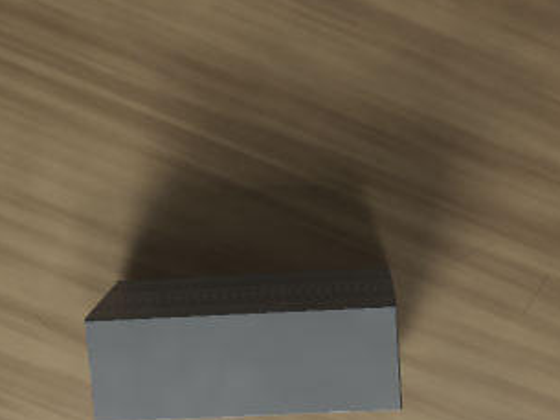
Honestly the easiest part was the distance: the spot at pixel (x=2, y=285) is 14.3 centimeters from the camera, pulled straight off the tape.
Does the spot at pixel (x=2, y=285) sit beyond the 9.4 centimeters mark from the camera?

yes

